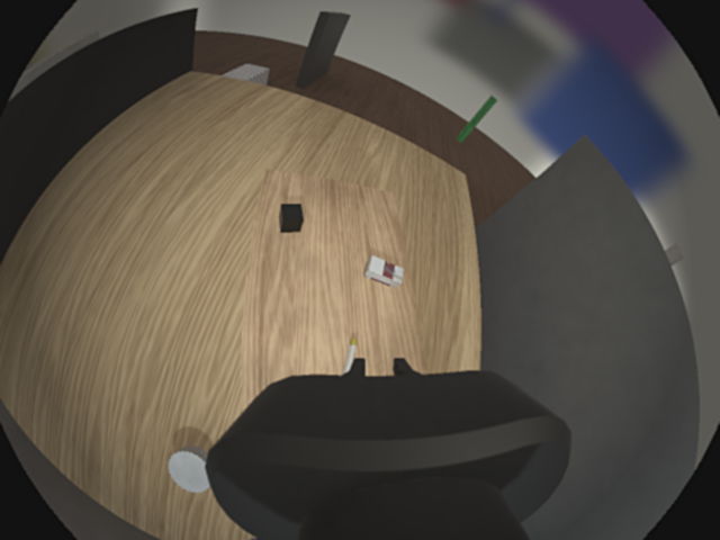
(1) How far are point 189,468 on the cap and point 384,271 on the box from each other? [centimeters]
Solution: Around 41.6 cm.
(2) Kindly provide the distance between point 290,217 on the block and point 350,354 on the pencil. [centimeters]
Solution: About 23.1 cm, straight-line.
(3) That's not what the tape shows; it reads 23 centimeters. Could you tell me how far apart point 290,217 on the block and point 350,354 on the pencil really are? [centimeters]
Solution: I get 23 cm.
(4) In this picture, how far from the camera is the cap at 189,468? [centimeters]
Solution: It's 16.8 cm away.
